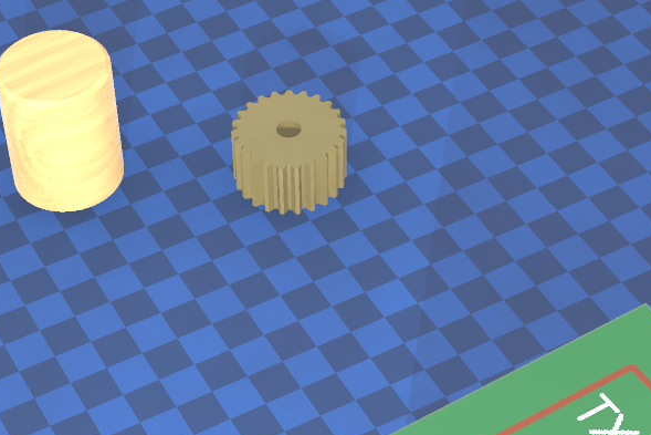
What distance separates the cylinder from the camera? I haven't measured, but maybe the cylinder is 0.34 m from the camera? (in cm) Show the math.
Real size ≈ 5.6 cm
Edges: (45, 31), (78, 209)
Apparent size = √((78 − 45)² + (209 − 31)²) = 181 px
Focal length ≈ 1860 px
Depth = focal length × real size ÷ apparent size = 1860 × 5.6 ÷ 181 = 57.5 cm
